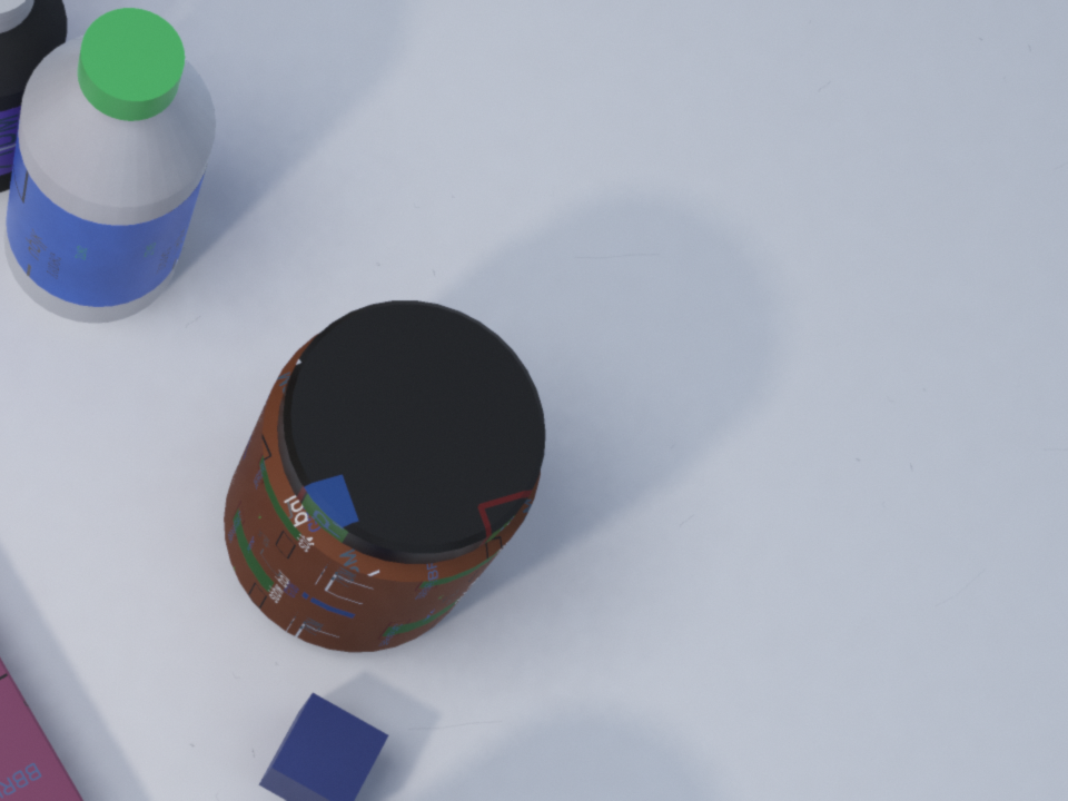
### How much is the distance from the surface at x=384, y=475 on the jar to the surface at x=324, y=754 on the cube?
10.5 centimeters or so.

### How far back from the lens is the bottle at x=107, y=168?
Approximately 75.4 centimeters.

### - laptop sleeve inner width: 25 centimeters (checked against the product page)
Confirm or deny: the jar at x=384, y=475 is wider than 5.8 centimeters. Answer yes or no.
Yes

